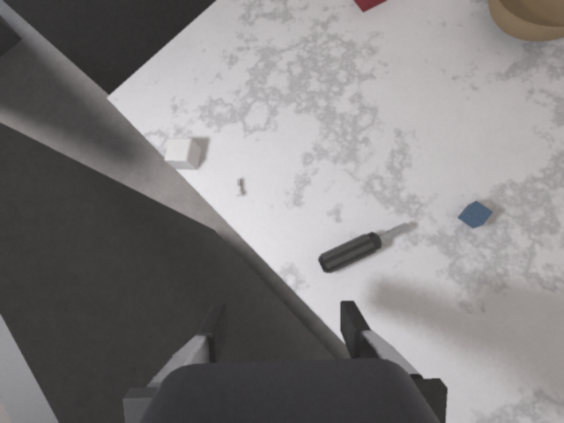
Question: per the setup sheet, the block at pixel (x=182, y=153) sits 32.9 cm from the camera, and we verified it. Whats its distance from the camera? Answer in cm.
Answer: The range from the camera to the block at pixel (x=182, y=153) is 32.9 cm.

